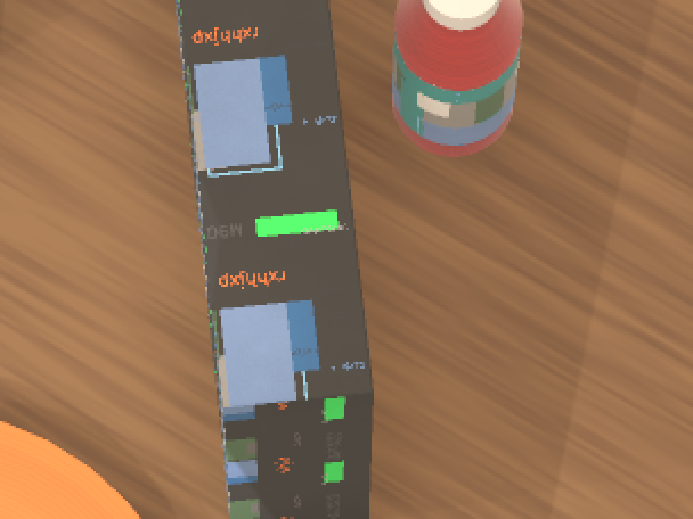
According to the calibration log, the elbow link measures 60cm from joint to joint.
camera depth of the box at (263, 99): 182cm
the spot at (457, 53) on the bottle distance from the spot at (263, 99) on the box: 12cm
